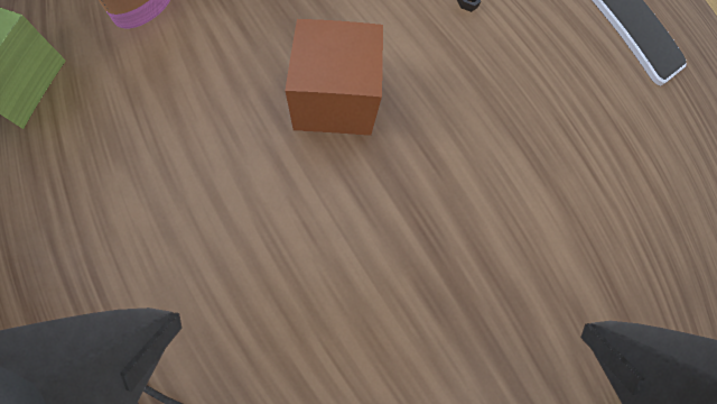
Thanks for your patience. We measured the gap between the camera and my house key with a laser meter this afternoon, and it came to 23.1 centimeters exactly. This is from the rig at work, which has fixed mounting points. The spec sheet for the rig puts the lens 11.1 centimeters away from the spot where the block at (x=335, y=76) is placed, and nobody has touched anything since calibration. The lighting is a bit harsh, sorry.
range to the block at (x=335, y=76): 11.1 centimeters
